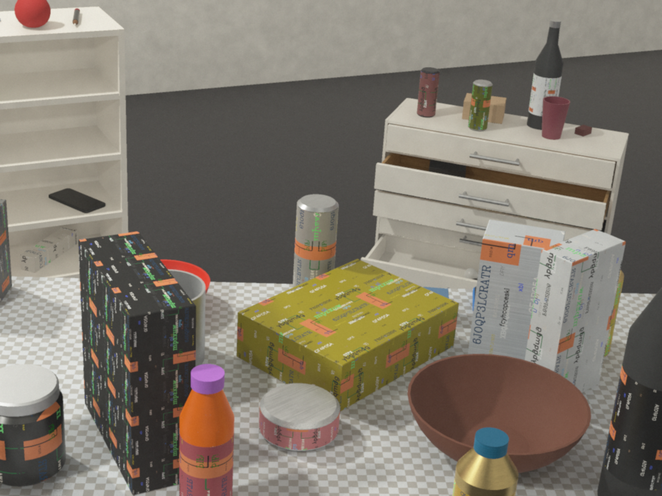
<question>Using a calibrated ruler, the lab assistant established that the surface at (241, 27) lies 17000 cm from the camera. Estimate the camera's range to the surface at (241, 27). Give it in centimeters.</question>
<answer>That 17000 cm doesn't fit this picture. I'd estimate 469.3 cm.</answer>
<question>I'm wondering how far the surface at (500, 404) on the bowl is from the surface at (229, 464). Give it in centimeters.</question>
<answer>~35.5 cm.</answer>
